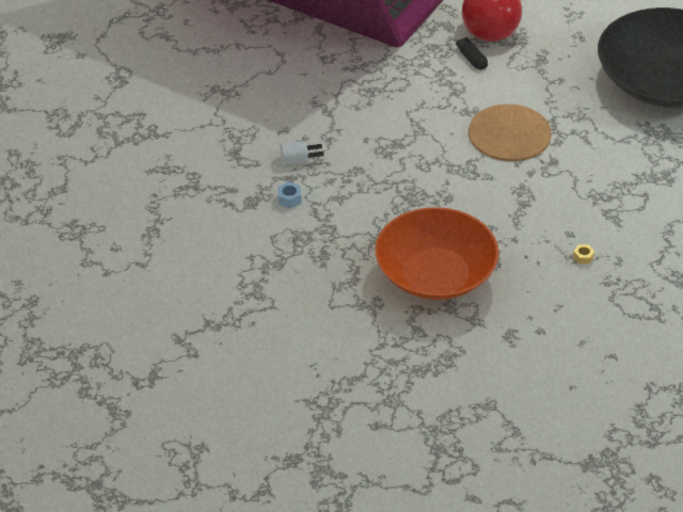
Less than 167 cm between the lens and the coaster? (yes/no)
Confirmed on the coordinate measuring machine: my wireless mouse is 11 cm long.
No
